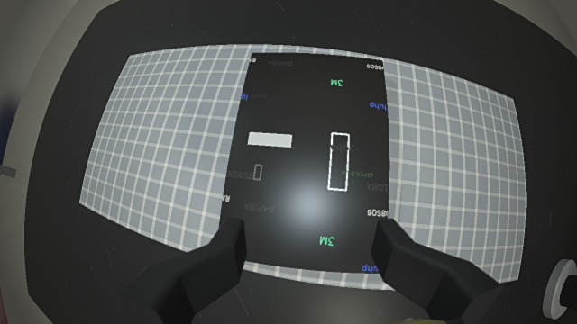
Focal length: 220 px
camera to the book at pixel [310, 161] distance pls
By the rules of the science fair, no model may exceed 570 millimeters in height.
About 171 millimeters
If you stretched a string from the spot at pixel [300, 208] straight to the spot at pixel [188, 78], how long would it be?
About 195 millimeters
